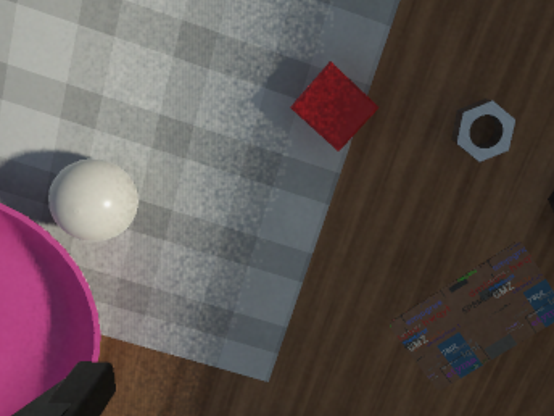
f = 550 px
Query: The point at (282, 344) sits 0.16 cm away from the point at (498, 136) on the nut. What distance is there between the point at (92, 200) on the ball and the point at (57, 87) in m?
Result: 0.066 m
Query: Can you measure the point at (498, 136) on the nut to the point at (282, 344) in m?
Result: About 0.163 m, going by the photo. Is 0.16 cm a typo?
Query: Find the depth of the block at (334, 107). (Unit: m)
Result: 0.256 m
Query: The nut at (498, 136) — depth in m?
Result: 0.263 m
